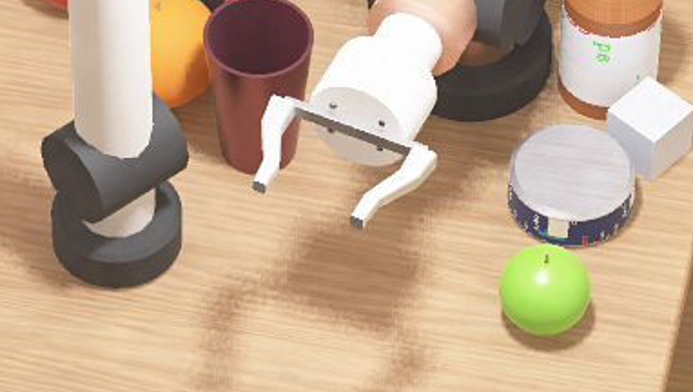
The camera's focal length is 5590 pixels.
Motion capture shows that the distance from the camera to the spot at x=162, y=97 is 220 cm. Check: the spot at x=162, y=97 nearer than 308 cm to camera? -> Yes
